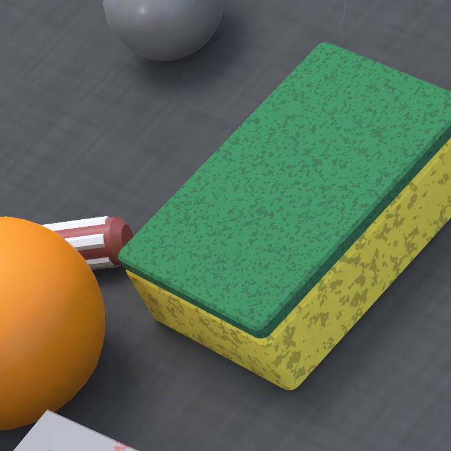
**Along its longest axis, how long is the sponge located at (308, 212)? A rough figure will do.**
Around 11 cm

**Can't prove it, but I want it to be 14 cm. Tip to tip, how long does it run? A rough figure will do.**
Around 11 cm

